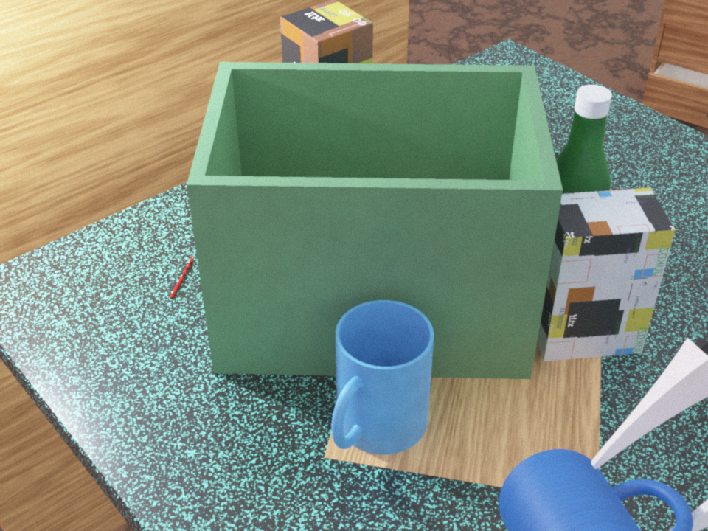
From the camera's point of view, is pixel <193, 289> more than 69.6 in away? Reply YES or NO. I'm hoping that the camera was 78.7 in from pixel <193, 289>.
NO

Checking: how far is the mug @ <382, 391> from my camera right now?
31.2 in

